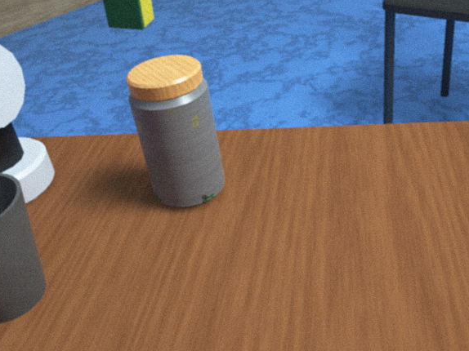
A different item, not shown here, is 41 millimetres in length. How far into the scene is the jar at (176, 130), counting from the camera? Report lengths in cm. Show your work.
Actual size ≈ 13.4 cm
Endpoints: (161, 57), (190, 206)
Size in pixels = √((190 - 161)² + (206 - 57)²) = 152 px
Focal length ≈ 520 px
Distance from the camera = focal length · actual size / size in pixels = 520 · 13.4 / 152 = 45.8 cm
